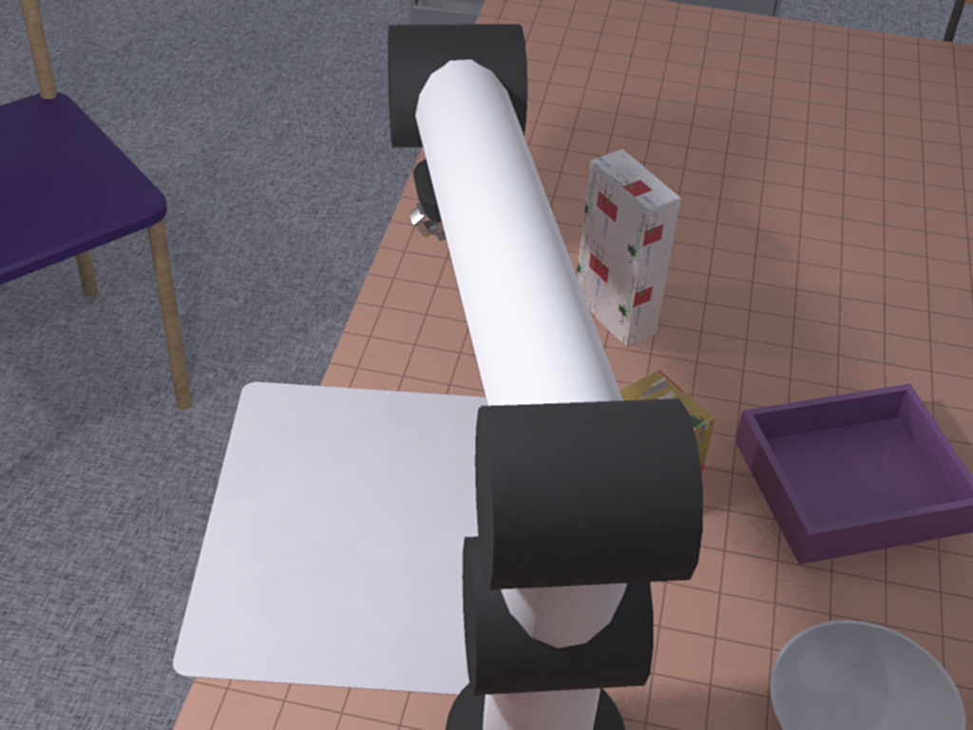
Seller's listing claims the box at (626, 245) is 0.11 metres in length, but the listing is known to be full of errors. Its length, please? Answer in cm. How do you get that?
Distance from the camera ≈ 134.5 cm
Opposite edges: (616, 336), (637, 162)
Span in pixels = √((637 − 616)² + (336 − 162)²) = 175 px
Focal length ≈ 1350 px
Real span = distance from the camera × span in pixels / focal length = 134.5 × 175 / 1350 = 17.4 cm
